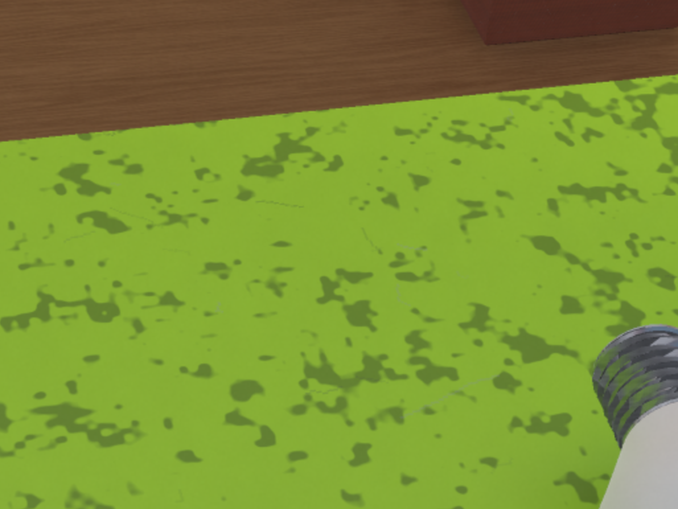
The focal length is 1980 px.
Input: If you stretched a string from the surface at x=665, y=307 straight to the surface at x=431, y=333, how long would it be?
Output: approximately 6.4cm
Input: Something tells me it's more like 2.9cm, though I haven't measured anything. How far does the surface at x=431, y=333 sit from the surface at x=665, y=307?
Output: approximately 6.4cm
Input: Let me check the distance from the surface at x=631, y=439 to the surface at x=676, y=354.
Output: approximately 2.8cm
